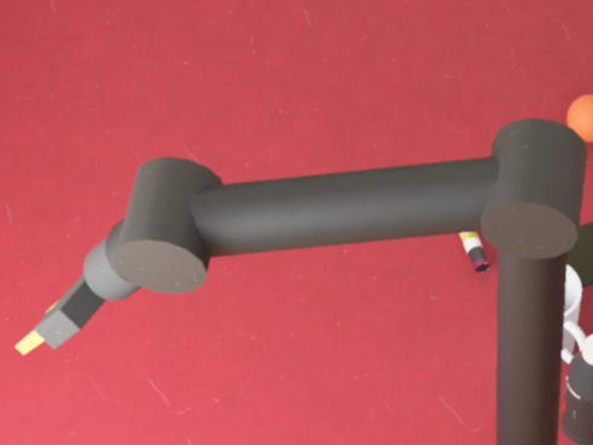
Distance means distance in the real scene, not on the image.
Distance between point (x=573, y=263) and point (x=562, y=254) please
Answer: That's roughly 0.71 metres.
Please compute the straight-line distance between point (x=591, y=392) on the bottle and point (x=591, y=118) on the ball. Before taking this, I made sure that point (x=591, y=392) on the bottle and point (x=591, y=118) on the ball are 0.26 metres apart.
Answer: It comes to 0.26 metres.
